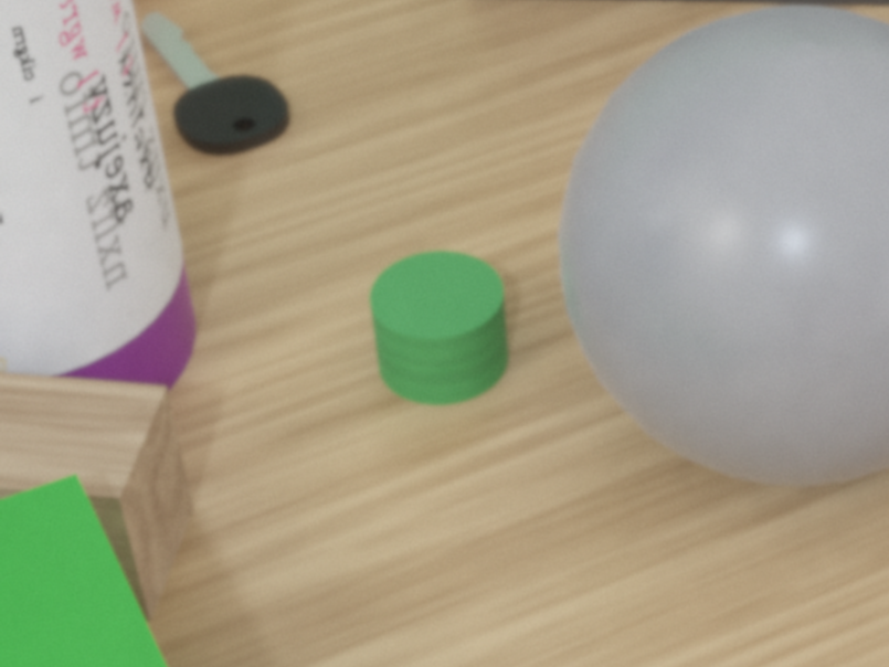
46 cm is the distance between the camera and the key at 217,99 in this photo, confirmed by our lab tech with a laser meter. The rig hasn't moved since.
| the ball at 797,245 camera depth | 33 cm |
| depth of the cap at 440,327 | 39 cm |
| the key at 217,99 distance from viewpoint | 46 cm |
